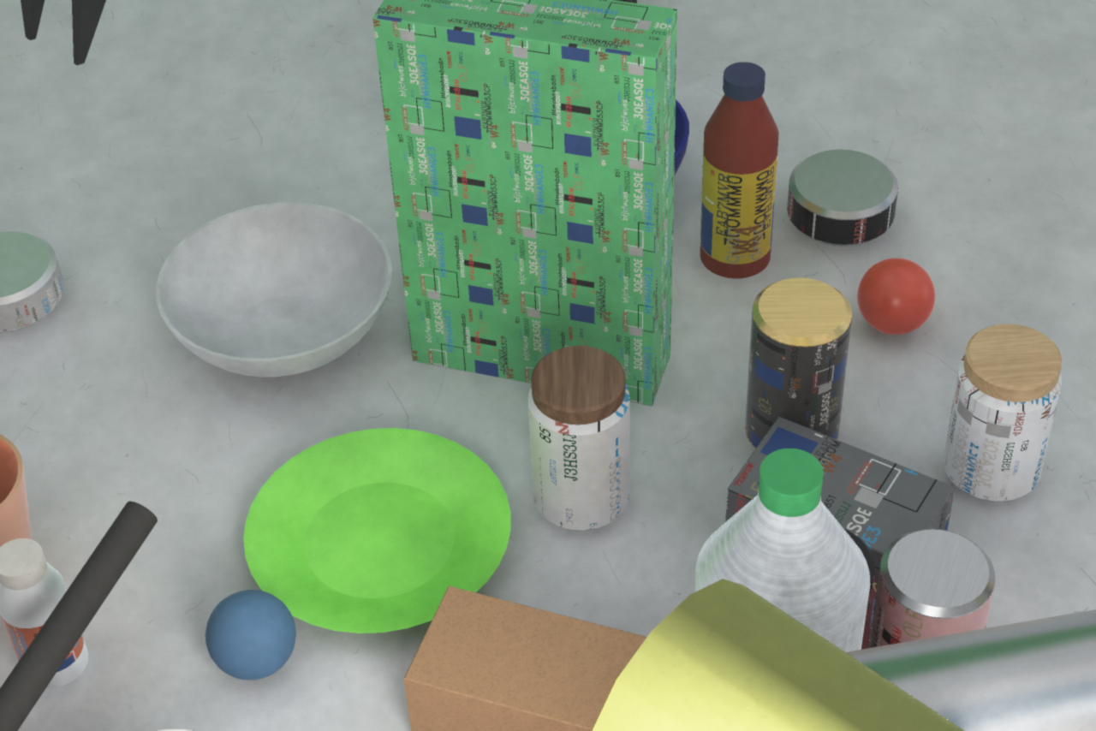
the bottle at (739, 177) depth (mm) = 1388
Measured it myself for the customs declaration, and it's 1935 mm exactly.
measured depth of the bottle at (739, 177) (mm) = 1935
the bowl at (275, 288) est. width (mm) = 240
